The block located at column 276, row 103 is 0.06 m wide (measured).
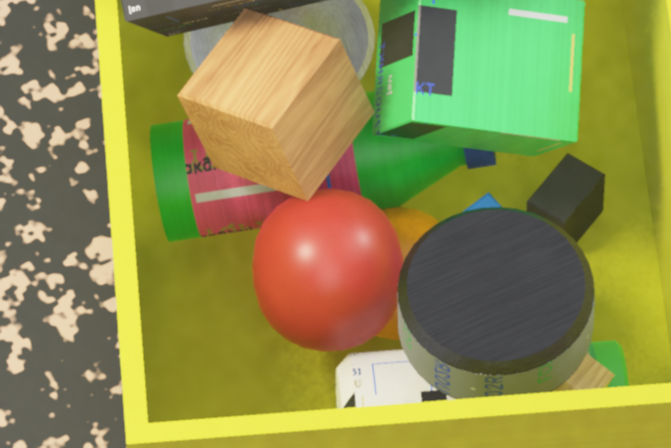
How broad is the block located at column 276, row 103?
0.06 m
